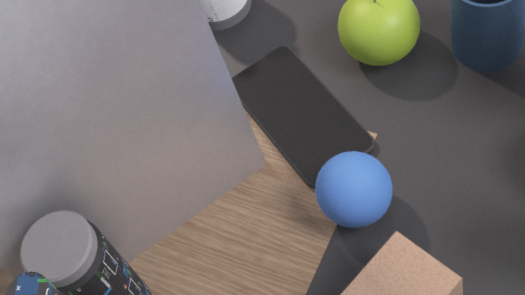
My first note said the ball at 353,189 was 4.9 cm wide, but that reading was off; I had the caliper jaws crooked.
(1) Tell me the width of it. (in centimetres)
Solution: 6.5 cm
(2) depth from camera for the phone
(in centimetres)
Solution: 82.7 cm
